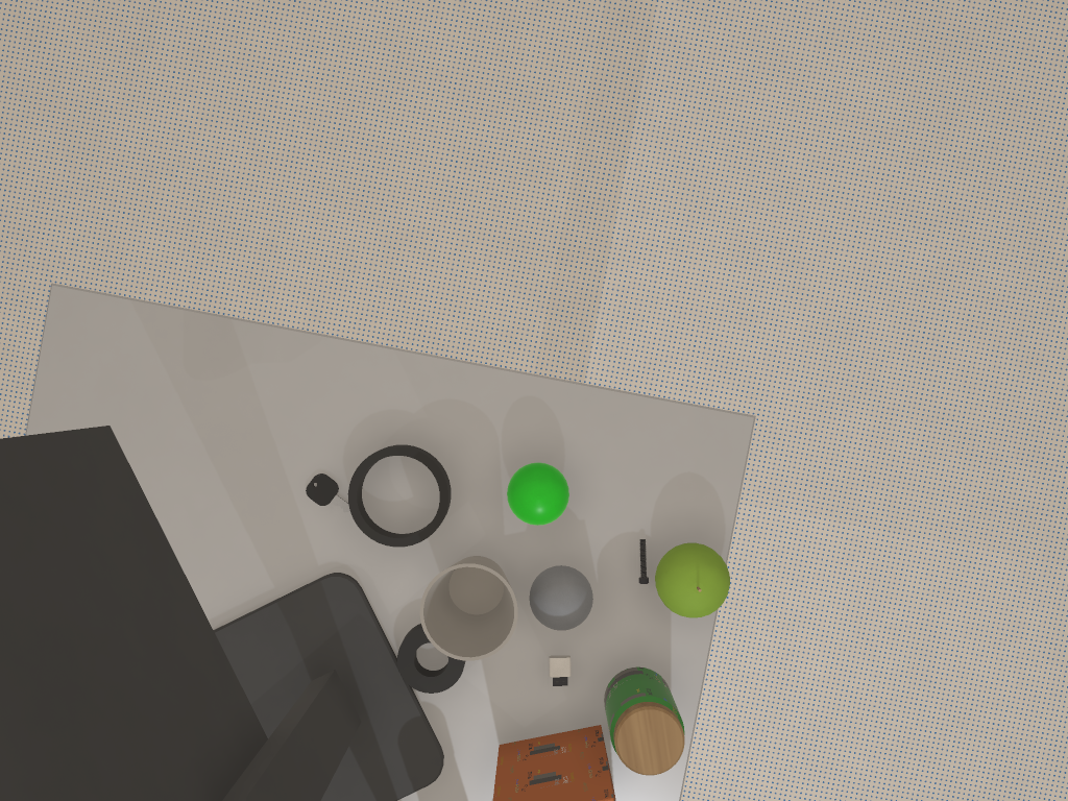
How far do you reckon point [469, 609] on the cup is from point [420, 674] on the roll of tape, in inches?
2.9 inches
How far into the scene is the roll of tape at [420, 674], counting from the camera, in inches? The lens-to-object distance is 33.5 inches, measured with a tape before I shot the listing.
33.5 inches
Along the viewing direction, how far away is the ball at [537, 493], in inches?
31.8 inches
